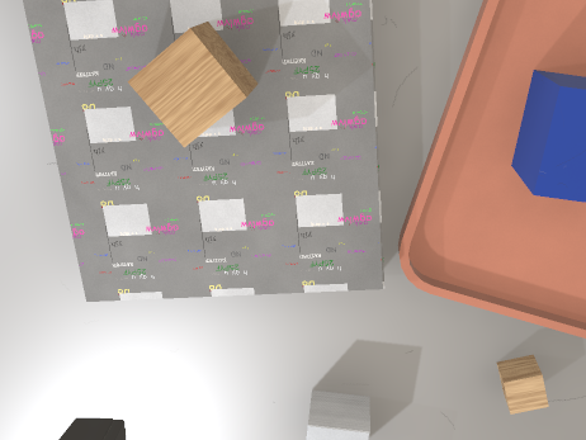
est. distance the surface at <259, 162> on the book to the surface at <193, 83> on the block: 6 cm.
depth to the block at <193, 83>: 31 cm.
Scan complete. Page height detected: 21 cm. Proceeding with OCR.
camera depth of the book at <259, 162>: 36 cm.
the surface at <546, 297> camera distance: 40 cm.
